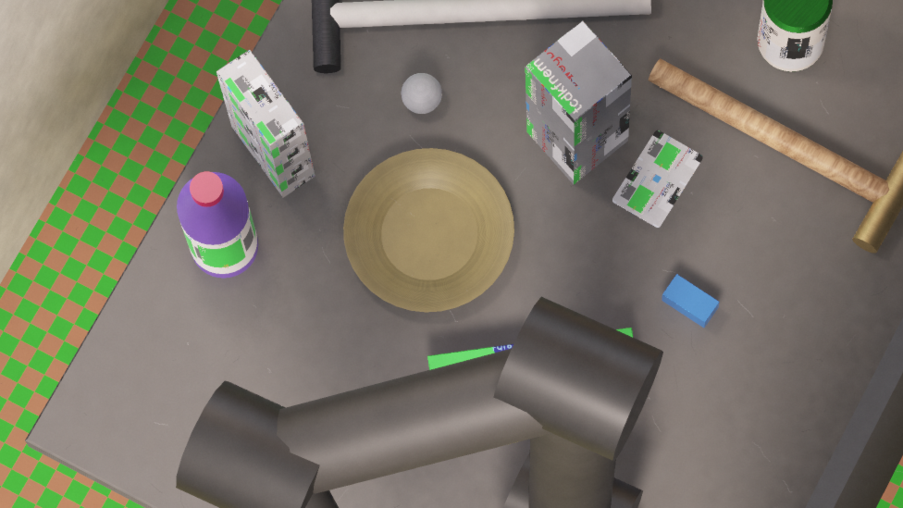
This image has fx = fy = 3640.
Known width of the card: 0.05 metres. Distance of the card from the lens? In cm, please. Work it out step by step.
Physical size = 5.0 cm, as given
Opposite edges: (635, 164), (680, 193)
Apparent size = sqrt((680 - 635)**2 + (193 - 164)**2) = 54 px
Depth = focal length * physical size / apparent size = 3640 * 5.0 / 54 = 337.0 cm
